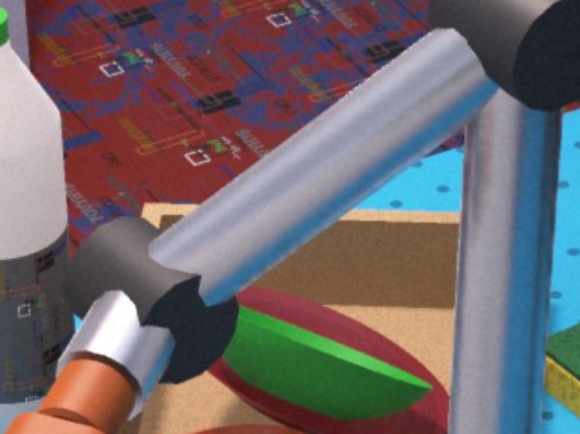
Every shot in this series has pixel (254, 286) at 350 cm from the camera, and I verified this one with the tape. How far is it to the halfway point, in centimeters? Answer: 175
